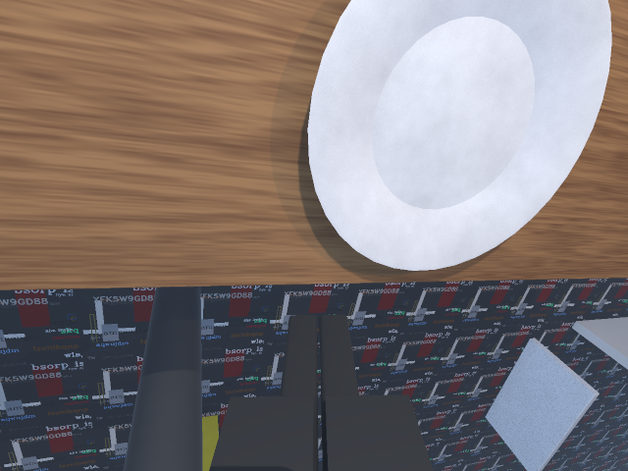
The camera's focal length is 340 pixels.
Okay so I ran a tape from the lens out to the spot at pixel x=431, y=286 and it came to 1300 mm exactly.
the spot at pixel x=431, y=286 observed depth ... 1300 mm
